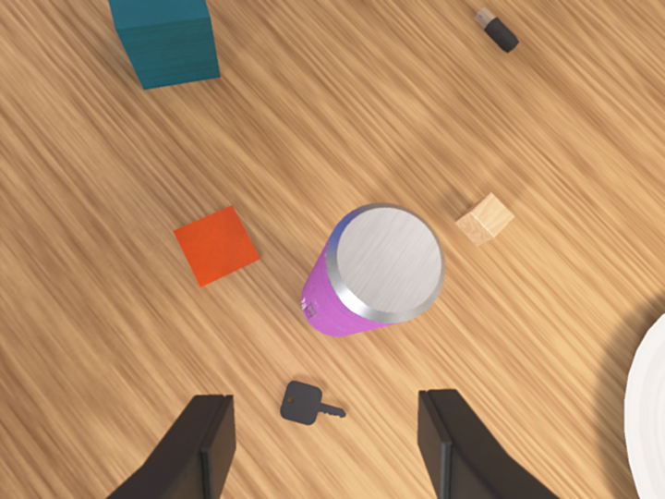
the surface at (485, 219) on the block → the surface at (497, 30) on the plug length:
7.9 in
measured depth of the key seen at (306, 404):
10.5 in
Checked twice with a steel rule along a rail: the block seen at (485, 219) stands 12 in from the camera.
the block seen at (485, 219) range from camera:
12 in
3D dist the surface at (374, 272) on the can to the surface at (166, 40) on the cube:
9.3 in
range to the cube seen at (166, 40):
10.9 in
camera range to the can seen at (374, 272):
6.5 in
